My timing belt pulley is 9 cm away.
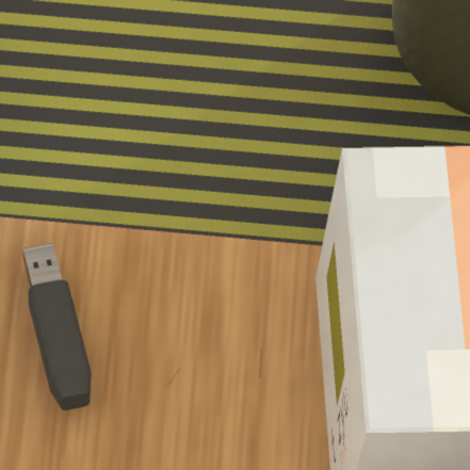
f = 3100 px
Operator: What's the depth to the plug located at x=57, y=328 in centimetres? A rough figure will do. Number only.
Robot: 79
